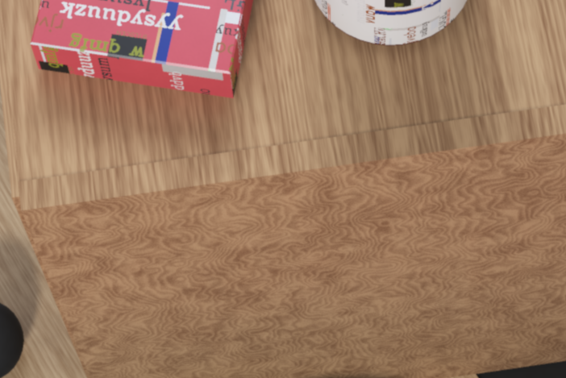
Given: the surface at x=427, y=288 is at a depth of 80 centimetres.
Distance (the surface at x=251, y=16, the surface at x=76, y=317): 14.7 centimetres
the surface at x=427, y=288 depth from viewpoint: 80 centimetres
